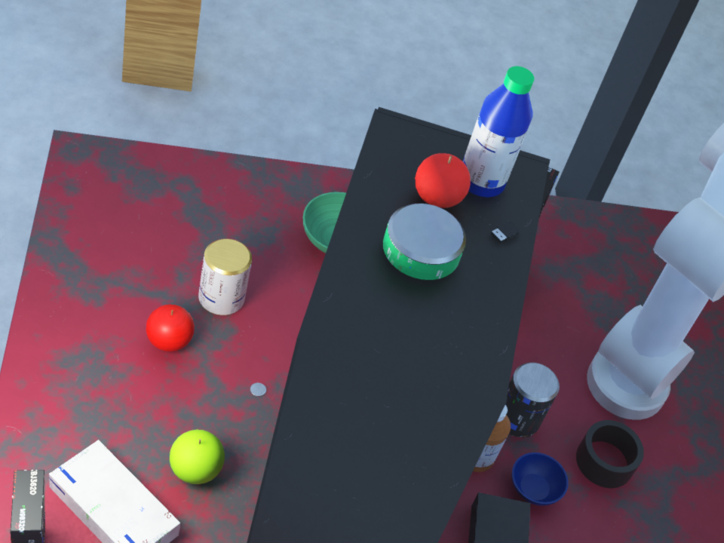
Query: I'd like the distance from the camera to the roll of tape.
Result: 6.5 feet
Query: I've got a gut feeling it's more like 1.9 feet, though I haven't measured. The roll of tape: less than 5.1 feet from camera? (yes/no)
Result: No
